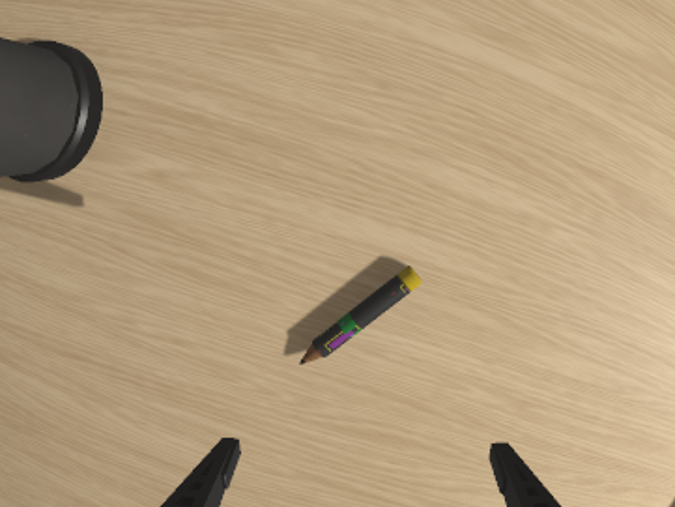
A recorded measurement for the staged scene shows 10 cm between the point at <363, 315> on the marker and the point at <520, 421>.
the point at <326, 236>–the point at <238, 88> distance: 8 cm
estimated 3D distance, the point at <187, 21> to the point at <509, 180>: 16 cm
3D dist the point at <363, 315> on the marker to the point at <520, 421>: 10 cm
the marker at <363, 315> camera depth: 20 cm
